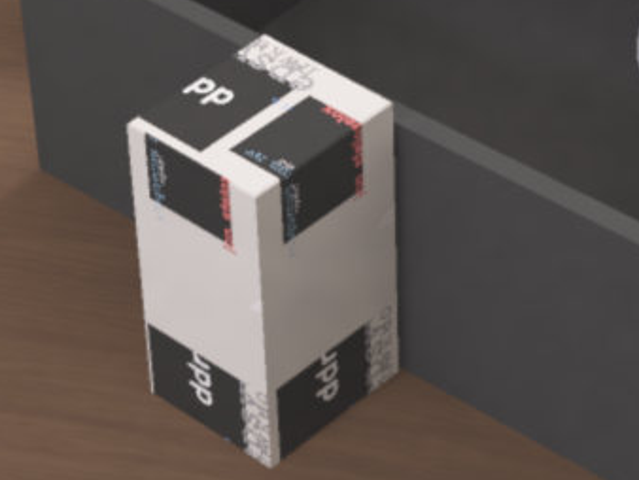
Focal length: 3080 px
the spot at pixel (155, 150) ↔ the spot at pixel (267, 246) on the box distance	0.054 m.
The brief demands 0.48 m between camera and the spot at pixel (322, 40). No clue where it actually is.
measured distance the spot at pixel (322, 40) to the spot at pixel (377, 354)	0.223 m.
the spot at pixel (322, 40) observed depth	1.353 m.
